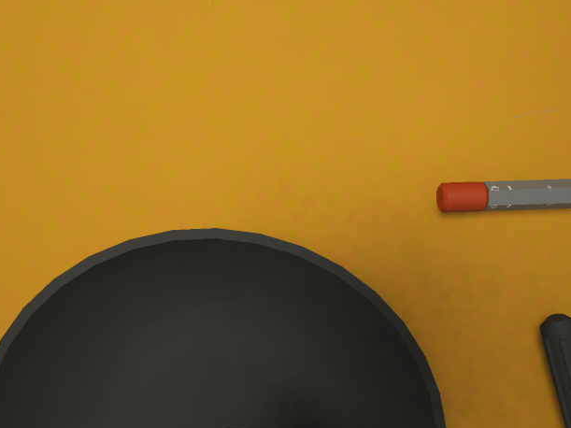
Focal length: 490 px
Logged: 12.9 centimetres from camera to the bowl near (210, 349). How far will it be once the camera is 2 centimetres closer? It works out to 10.9 centimetres.
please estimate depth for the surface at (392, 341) 11.2 centimetres from the camera.
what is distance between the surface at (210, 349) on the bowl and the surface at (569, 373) I get 9.2 centimetres.
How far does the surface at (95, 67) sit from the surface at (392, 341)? 9.7 centimetres
